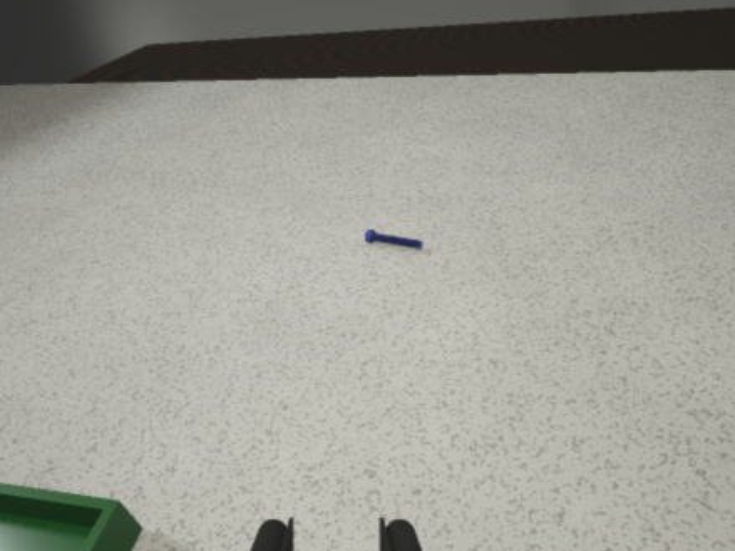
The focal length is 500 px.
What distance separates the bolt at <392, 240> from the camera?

338 millimetres.

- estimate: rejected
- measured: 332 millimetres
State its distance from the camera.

332 millimetres.

